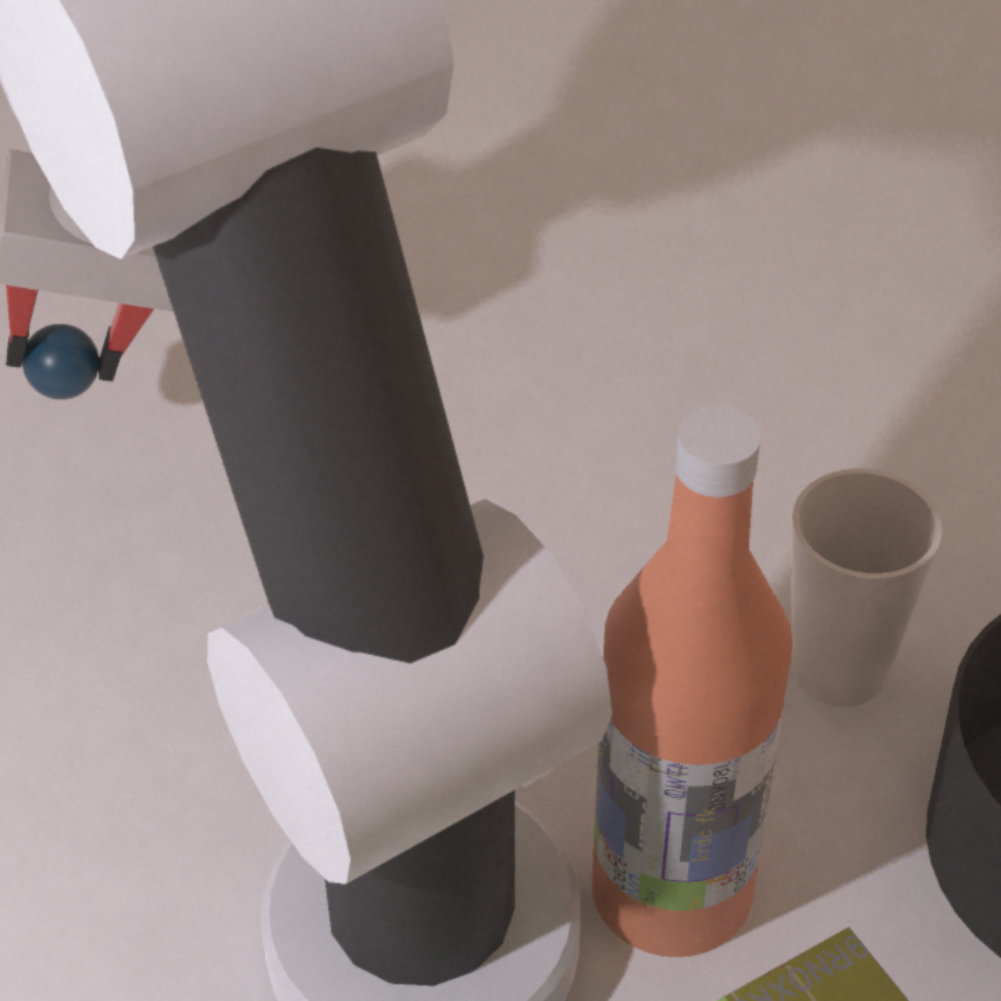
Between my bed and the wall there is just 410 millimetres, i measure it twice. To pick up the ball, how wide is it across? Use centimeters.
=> roughly 3.8 cm
